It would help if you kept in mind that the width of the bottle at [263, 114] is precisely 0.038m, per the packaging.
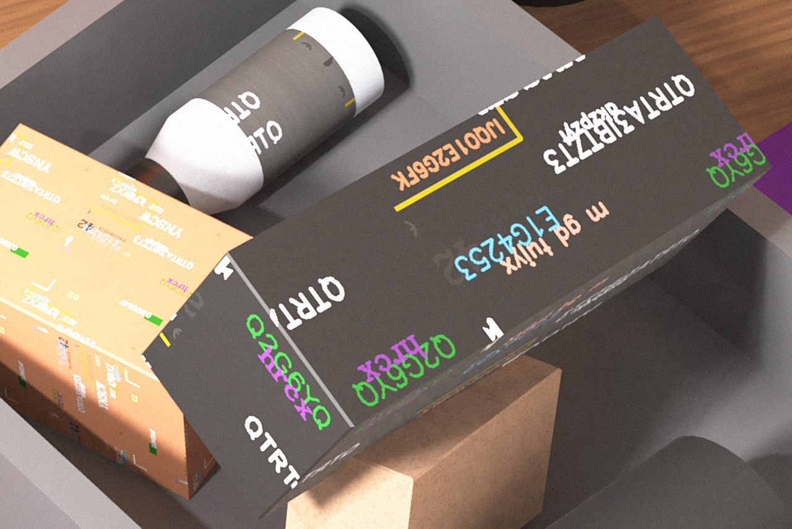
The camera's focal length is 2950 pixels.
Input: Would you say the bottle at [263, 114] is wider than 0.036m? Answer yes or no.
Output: yes
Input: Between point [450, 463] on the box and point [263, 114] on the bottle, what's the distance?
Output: I get 0.178m.
